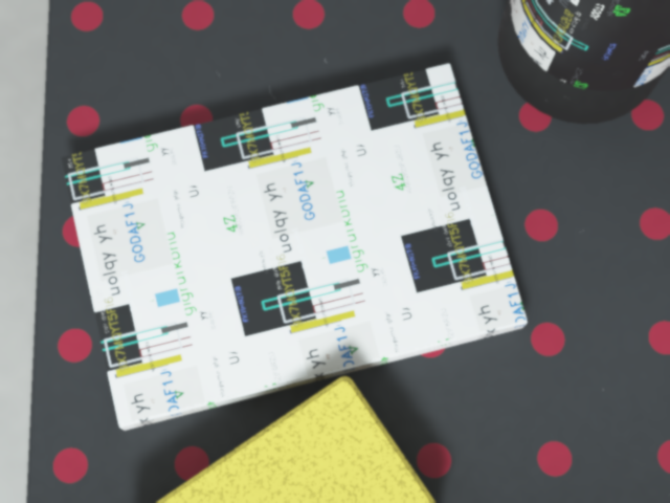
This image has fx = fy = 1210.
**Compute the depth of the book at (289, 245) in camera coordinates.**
51.3 cm

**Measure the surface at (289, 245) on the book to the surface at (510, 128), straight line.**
11.4 cm

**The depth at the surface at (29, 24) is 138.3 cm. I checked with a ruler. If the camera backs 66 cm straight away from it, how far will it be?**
204.3 cm

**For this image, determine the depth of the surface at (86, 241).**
51.2 cm

